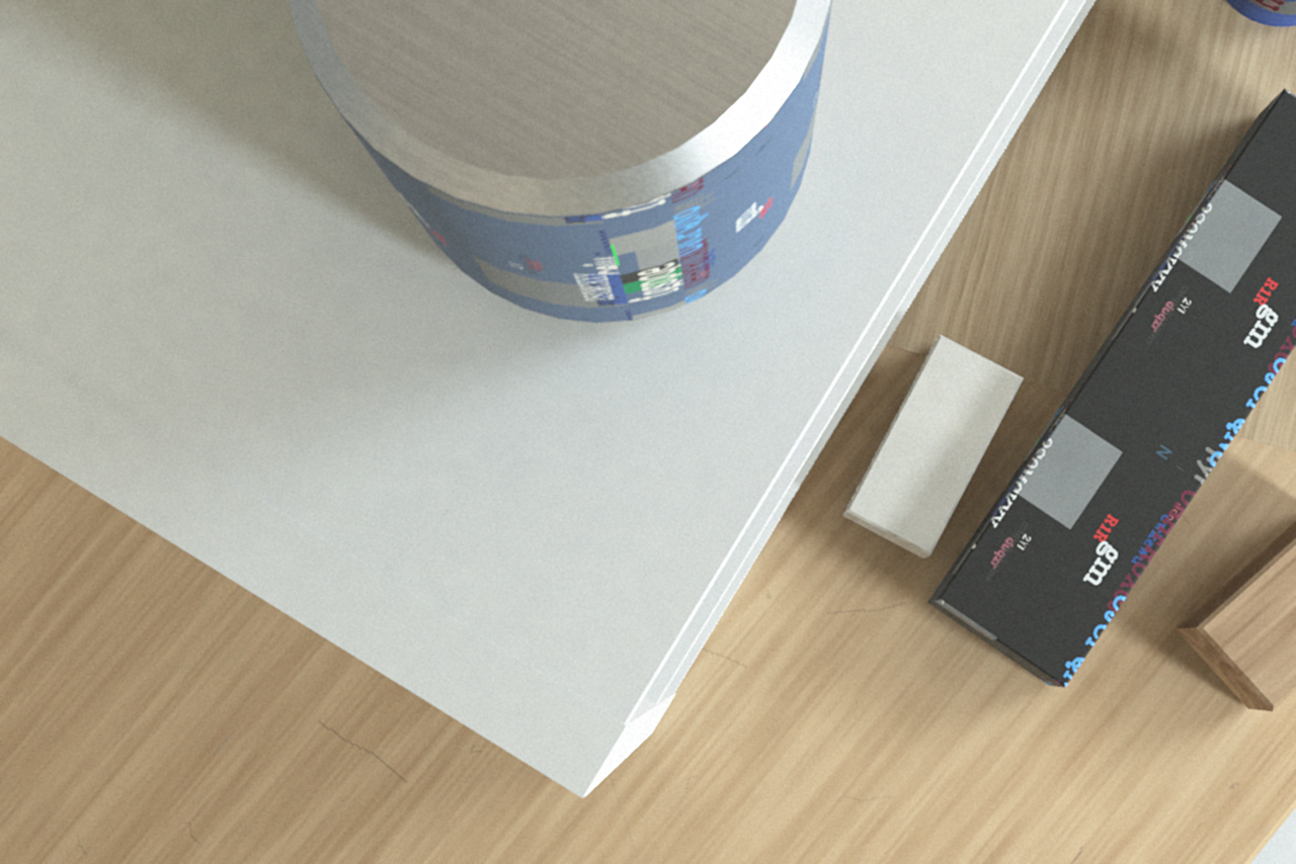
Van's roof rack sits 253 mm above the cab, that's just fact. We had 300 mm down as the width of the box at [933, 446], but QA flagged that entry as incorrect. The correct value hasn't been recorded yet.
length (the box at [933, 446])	63 mm
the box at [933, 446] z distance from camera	726 mm
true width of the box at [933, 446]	29 mm
